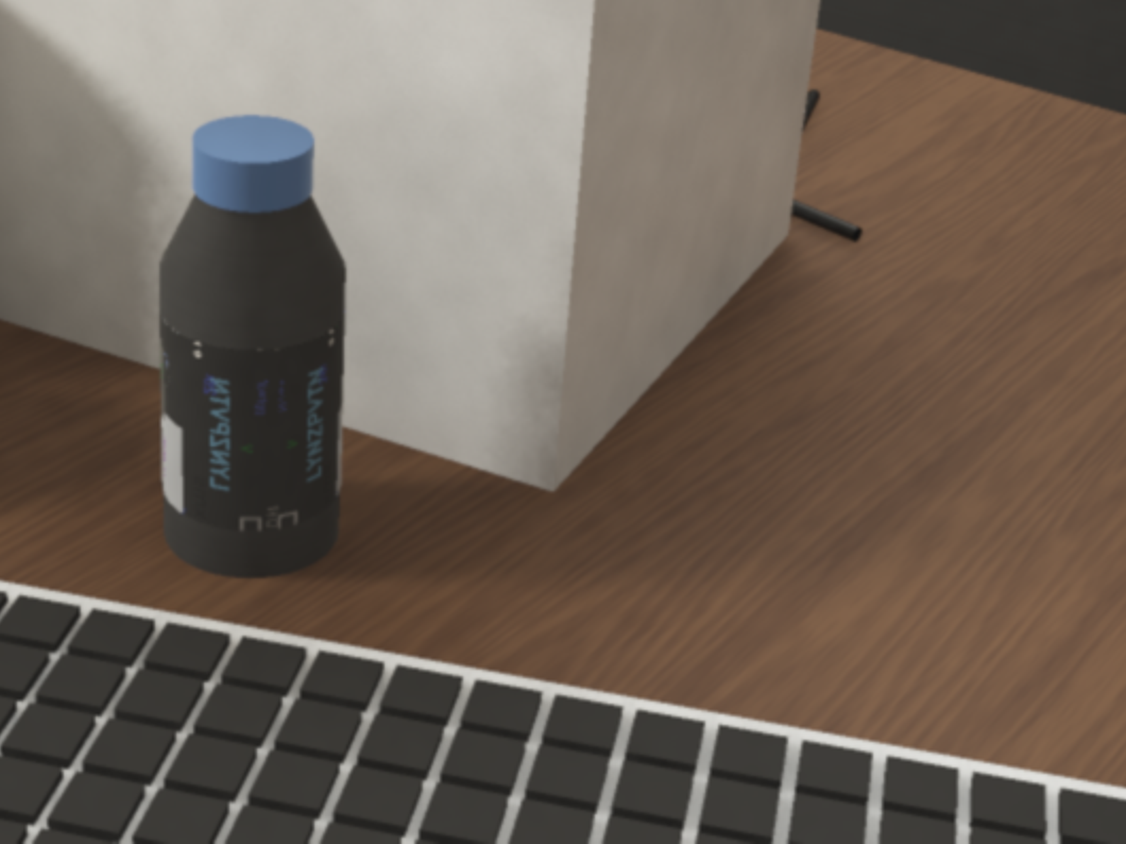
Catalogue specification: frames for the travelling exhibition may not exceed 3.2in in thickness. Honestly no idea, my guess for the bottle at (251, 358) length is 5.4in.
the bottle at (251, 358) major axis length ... 4.7in
